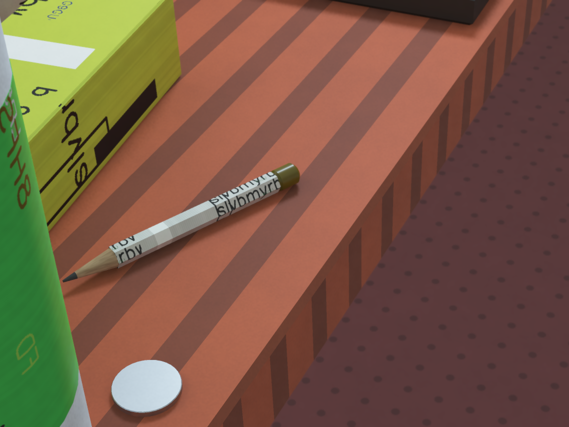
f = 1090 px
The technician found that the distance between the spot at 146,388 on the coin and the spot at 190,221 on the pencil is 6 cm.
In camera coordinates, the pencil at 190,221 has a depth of 30 cm.
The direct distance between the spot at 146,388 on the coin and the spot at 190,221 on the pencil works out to 6 cm.
